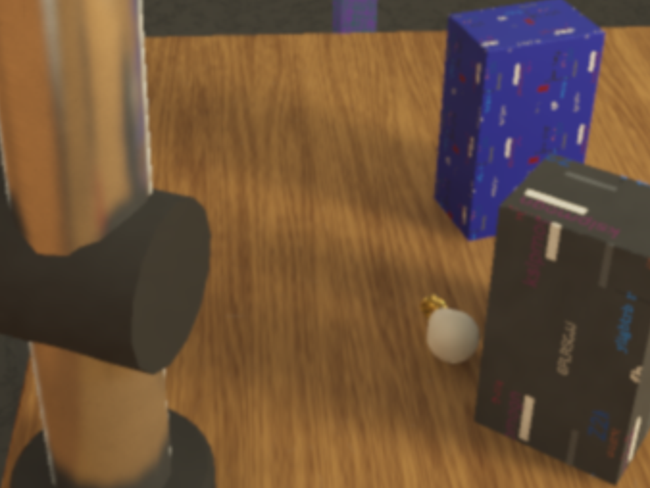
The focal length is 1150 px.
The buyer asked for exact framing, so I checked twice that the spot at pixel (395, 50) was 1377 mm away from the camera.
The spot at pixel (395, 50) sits 1377 mm from the camera.
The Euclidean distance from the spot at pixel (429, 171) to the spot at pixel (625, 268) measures 447 mm.
